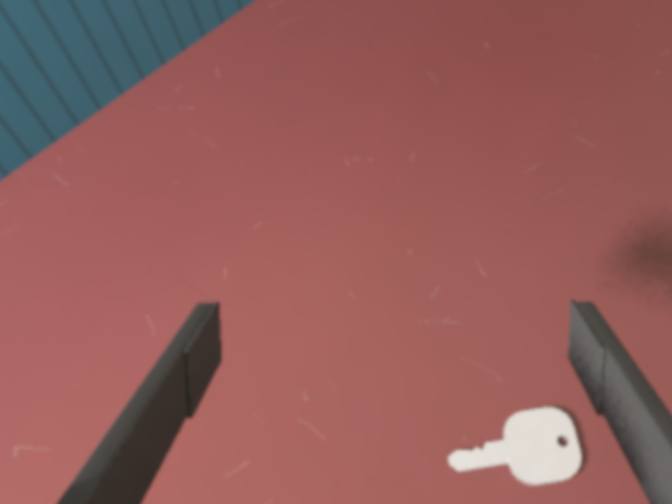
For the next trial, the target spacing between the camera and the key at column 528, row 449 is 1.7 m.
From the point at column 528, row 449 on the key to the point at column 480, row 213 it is 0.1 m.
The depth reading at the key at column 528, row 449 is 0.26 m.
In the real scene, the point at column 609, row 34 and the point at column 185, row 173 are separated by 0.21 m, point to point.
